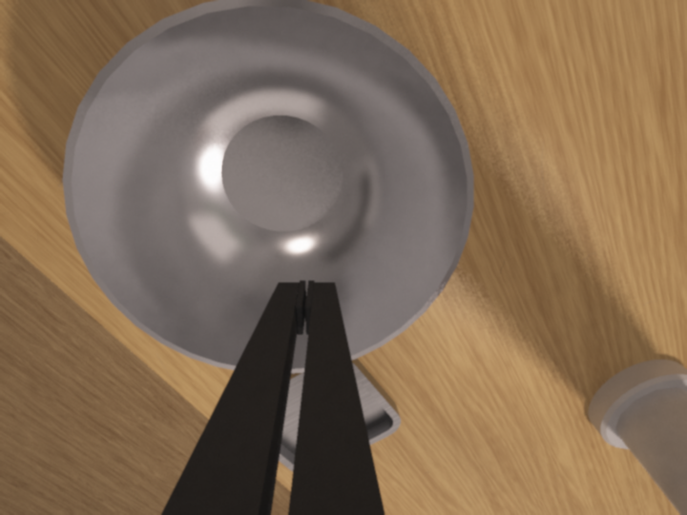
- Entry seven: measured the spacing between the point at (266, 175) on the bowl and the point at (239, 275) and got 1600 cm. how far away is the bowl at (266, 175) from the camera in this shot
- 23.7 cm
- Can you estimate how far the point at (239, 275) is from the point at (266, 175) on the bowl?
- About 5.9 cm, going by the photo. Is 1600 cm a typo?
